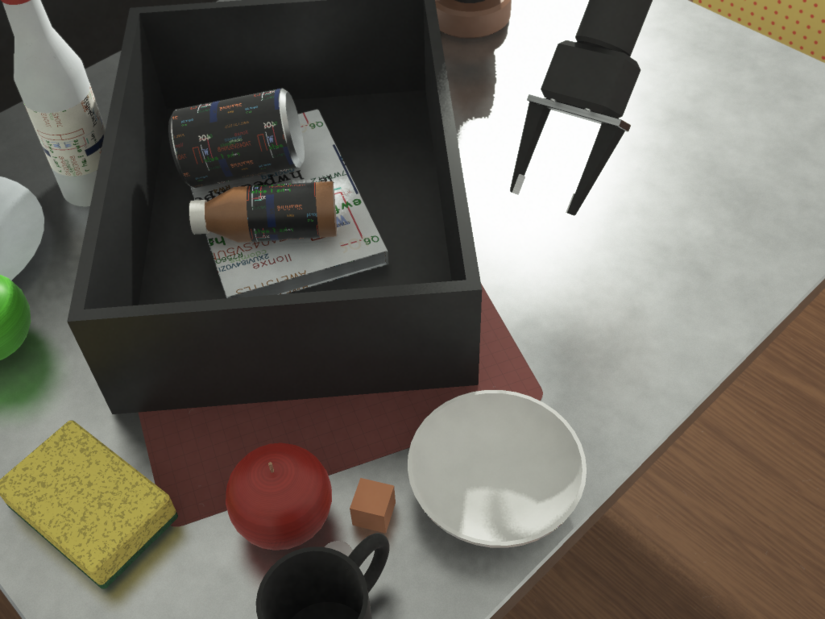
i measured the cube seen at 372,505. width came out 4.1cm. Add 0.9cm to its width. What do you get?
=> 5cm.
